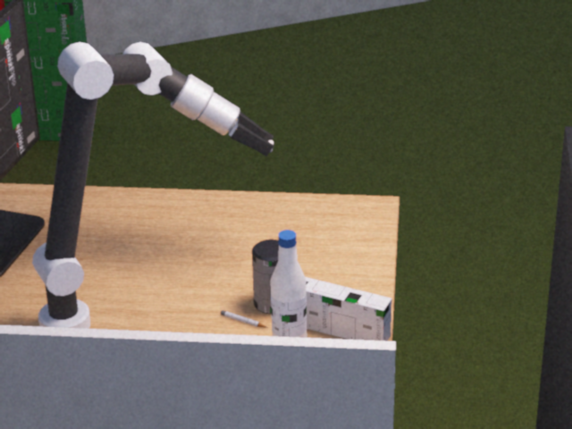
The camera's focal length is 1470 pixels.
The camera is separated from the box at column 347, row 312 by 2.5 m.
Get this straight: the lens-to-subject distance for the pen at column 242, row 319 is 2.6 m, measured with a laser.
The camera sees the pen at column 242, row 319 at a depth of 2.6 m.
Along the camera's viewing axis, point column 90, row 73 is 2.3 m out.
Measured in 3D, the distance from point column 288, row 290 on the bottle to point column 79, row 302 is 0.4 m.
